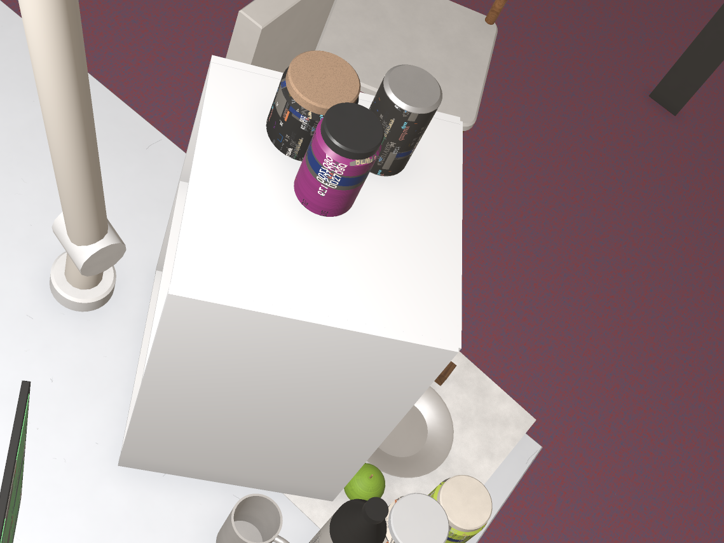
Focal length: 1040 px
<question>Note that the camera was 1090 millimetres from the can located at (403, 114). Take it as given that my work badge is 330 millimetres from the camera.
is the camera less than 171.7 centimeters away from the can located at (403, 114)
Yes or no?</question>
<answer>yes</answer>
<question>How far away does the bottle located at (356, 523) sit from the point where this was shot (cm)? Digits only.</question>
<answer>128.2</answer>
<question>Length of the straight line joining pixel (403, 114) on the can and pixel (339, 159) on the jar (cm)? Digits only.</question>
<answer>9.5</answer>
